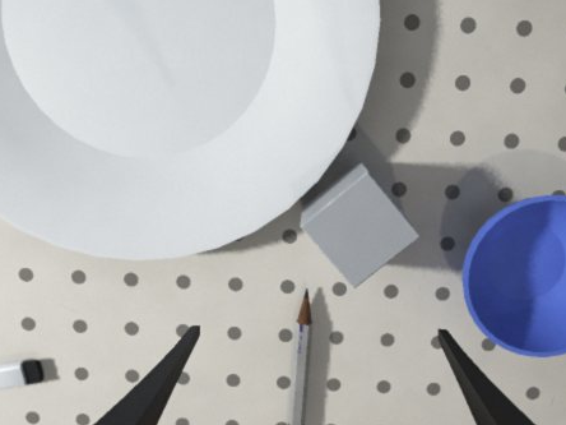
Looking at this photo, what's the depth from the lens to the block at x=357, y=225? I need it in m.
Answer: 0.24 metres or so.
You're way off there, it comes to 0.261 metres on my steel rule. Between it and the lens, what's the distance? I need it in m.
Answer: It's 0.261 metres, as stated.
